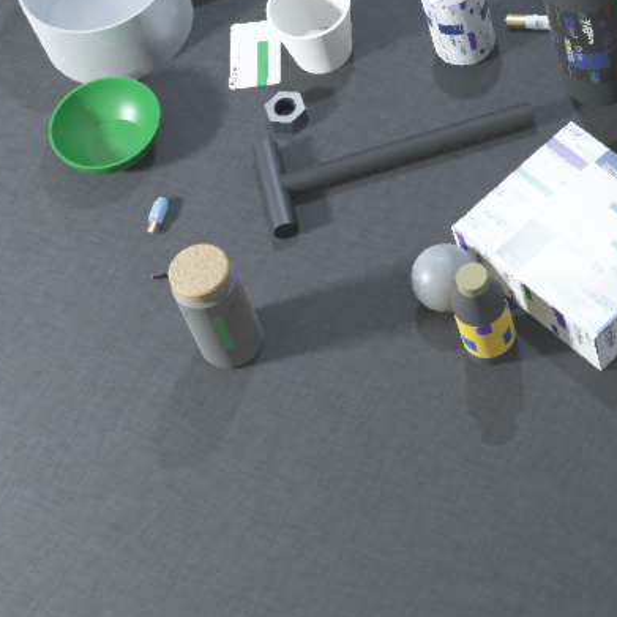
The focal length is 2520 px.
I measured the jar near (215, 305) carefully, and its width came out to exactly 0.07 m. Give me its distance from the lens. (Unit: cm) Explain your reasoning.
Actual span: about 7.0 cm (as stated)
Endpoints: (185, 318), (244, 292)
Apparent span = sqrt((244 - 185)^2 + (318 - 292)^2) = 64 px
Distance = focal length * actual span / apparent span = 2520 * 7.0 / 64 = 275.6 cm
